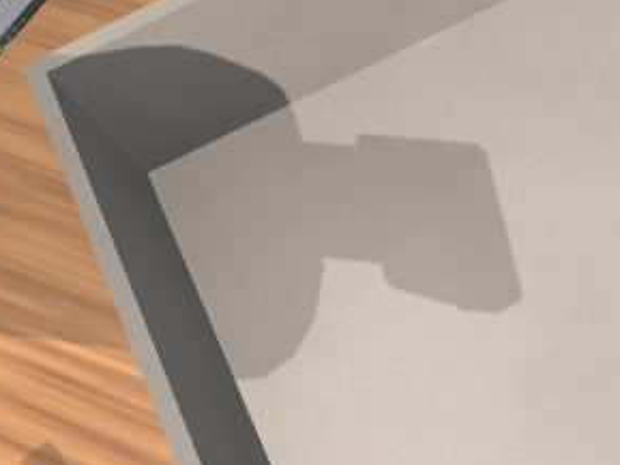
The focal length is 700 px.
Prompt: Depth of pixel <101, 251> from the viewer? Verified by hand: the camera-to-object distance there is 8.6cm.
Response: 8.6cm

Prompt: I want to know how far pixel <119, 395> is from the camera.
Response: About 12cm

